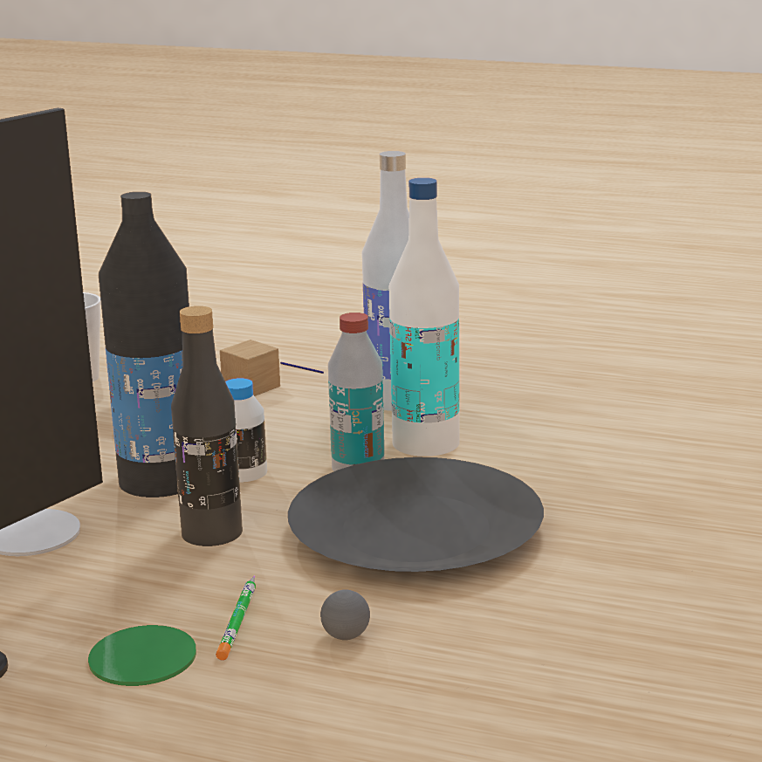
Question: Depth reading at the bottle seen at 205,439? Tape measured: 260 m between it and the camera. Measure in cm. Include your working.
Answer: 260 m can't be right, so I'll go by the picture.
Actual span ≈ 5.8 cm
Opposite edges: (173, 428), (235, 423)
Span in the image = √((235 − 173)² + (428 − 423)²) = 62 px
Focal length ≈ 1460 px
Distance from the camera = focal length × actual span / span in the image = 1460 × 5.8 / 62 = 136.6 cm
